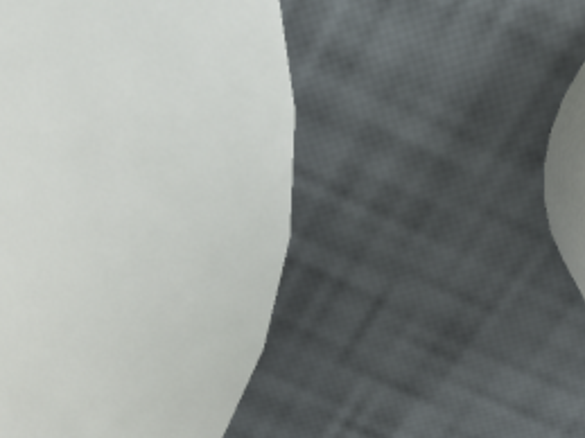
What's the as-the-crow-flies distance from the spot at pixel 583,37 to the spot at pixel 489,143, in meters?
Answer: 0.021 m
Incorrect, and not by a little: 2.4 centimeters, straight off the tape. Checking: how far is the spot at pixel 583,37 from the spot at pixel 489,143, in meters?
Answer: 0.024 m
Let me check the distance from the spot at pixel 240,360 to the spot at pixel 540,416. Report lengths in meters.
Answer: 0.069 m
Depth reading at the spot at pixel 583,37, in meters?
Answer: 0.188 m
